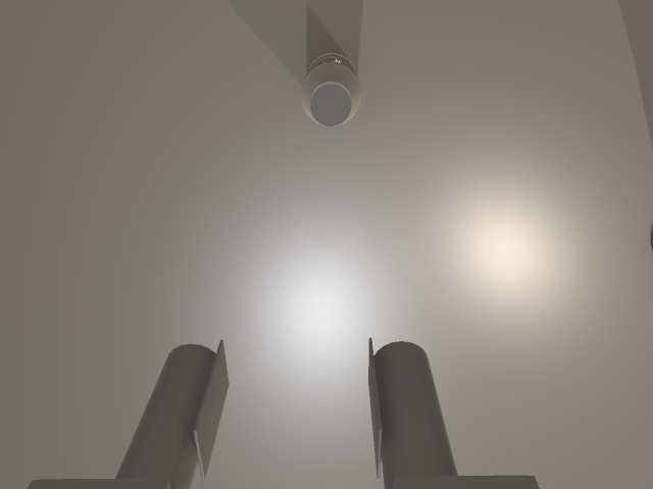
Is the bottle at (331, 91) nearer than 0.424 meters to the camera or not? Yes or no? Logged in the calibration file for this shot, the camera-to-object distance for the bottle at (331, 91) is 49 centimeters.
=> No.
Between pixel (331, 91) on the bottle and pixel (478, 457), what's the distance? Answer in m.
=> Approximately 0.716 meters.
